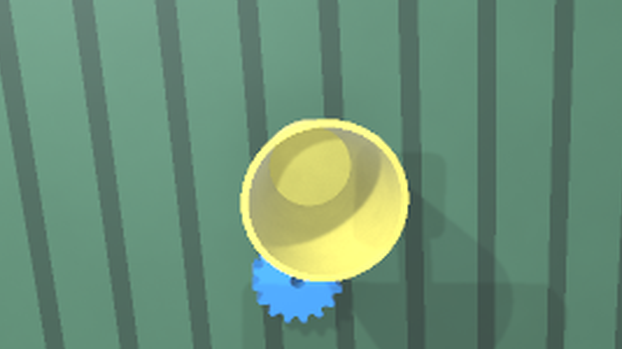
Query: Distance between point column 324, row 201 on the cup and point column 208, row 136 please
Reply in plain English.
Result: A straight line from point column 324, row 201 on the cup to point column 208, row 136 would be 0.073 m long.
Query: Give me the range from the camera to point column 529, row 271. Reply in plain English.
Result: The z-distance from the camera to point column 529, row 271 is 0.371 m.
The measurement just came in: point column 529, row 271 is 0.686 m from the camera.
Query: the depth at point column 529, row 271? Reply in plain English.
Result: The distance between the lens and point column 529, row 271 is 0.686 m.
